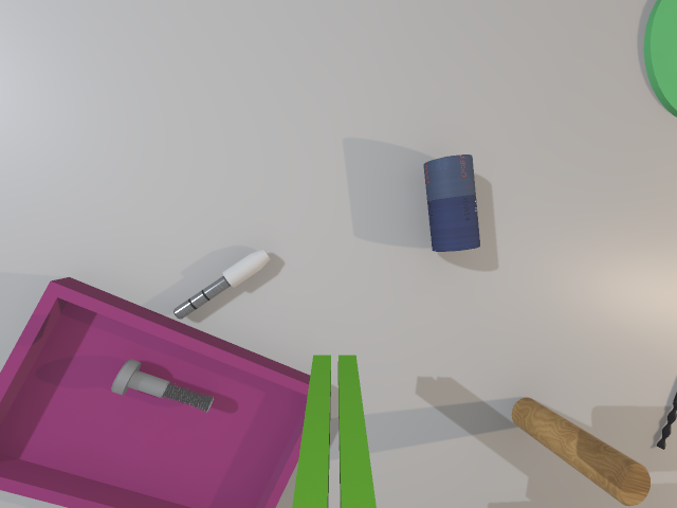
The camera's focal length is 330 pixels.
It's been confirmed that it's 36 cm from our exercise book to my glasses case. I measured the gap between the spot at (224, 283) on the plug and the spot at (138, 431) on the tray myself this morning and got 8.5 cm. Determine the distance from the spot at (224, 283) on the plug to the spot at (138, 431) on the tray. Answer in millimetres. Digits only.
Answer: 85
